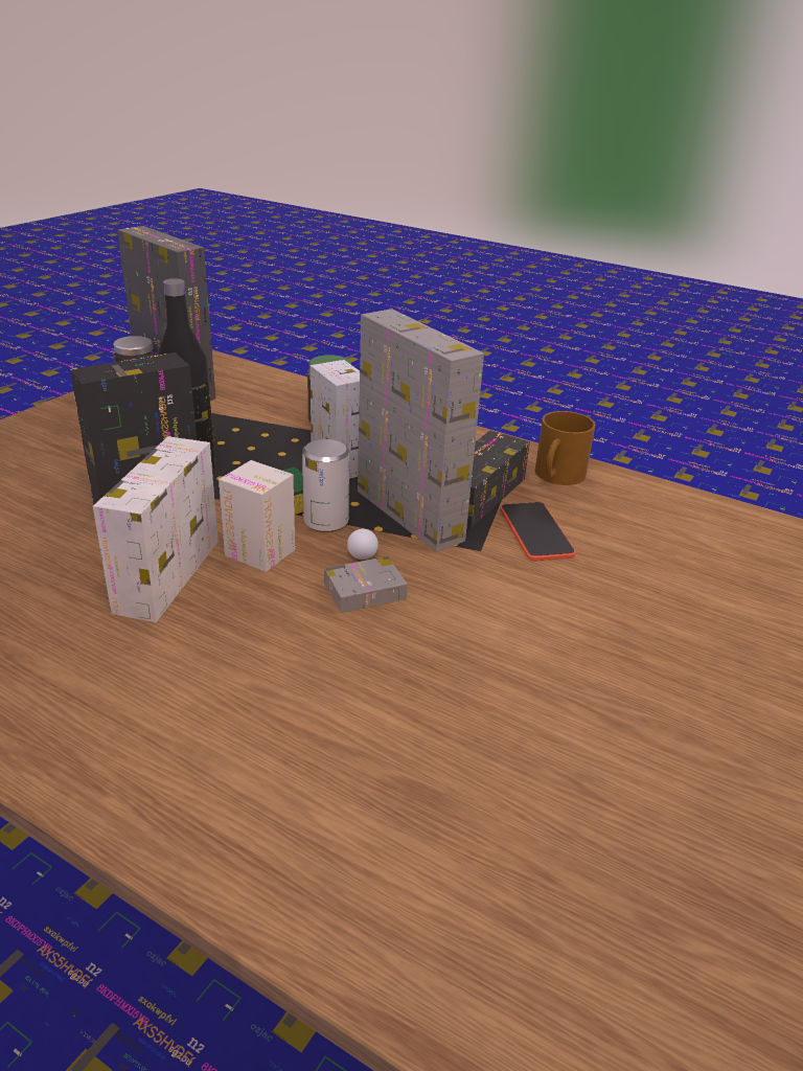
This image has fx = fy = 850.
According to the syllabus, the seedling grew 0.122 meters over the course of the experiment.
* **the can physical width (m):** 0.064
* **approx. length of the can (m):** 0.133
